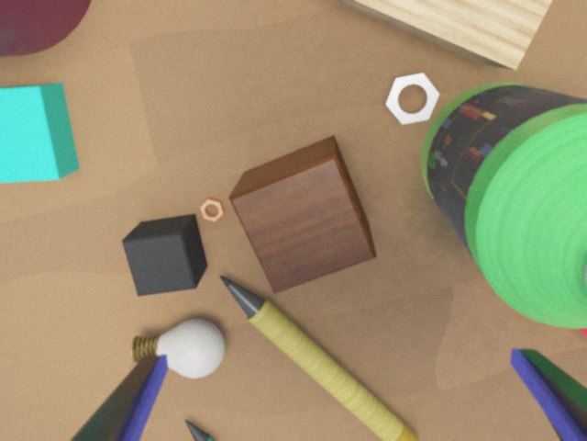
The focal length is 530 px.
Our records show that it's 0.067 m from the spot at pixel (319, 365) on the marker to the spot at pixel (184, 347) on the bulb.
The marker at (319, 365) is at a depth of 0.265 m.
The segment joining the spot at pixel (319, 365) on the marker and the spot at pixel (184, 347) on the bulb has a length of 0.067 m.
